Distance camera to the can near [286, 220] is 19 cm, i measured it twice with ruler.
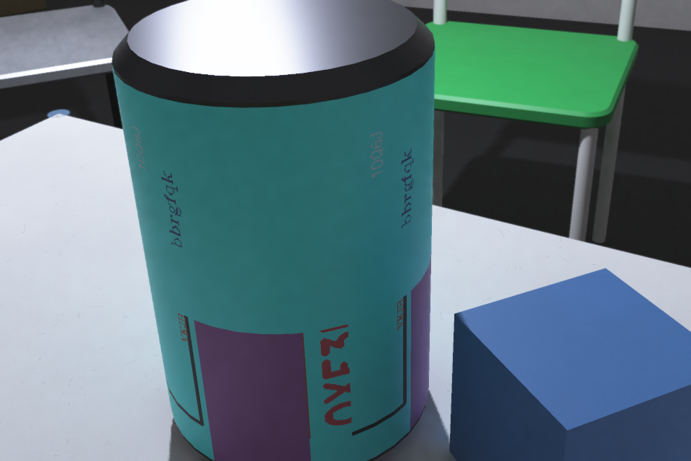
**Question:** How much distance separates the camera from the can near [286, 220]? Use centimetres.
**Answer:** 19 cm.

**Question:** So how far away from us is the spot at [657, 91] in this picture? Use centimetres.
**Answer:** 277.1 cm.

